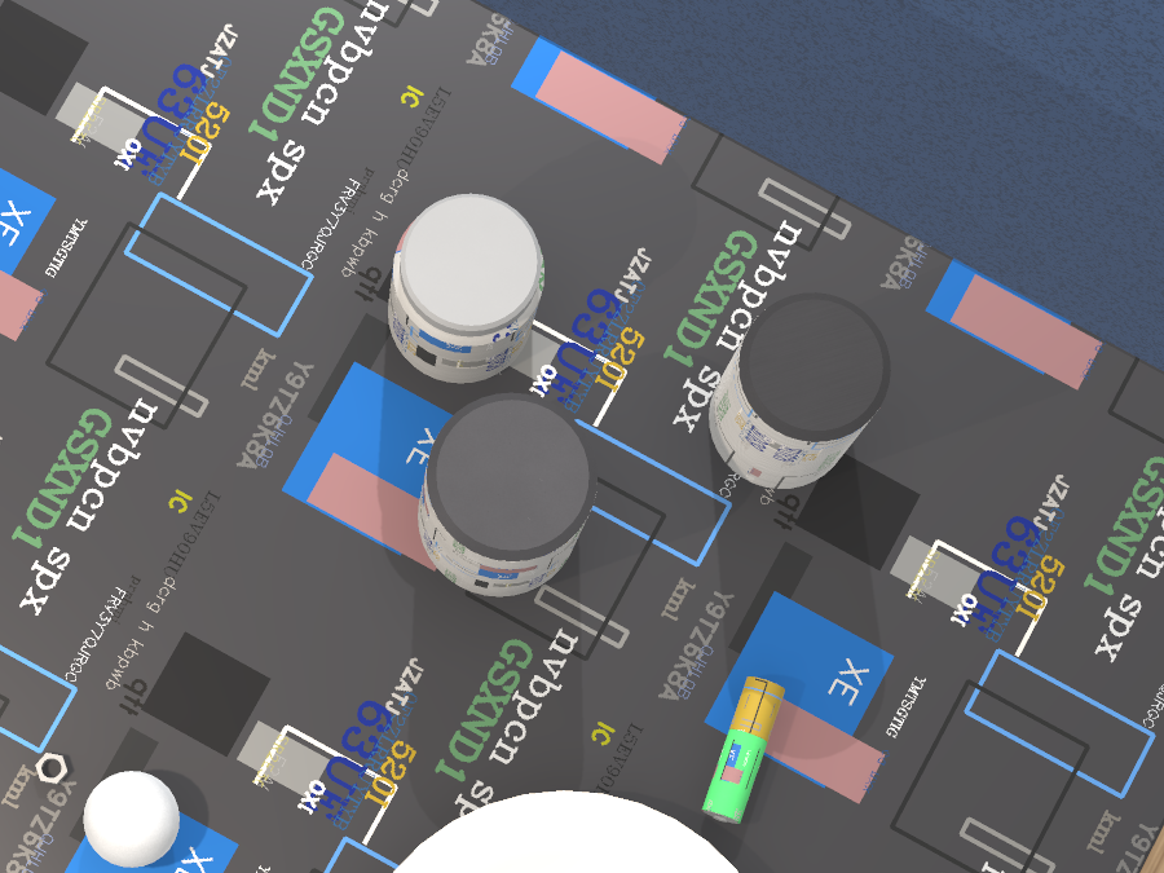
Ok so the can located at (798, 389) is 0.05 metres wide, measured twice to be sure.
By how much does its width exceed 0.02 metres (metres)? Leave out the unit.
0.03

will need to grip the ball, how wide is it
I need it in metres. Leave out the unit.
0.03

